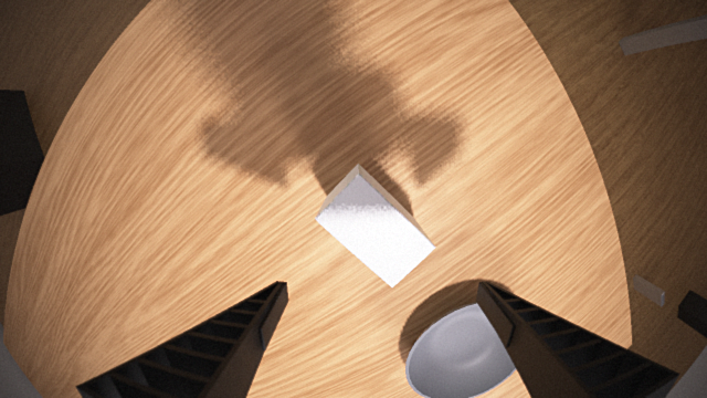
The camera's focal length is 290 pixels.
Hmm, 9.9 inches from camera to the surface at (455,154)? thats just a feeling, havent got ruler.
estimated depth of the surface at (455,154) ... 8.8 inches
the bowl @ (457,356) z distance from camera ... 10.2 inches
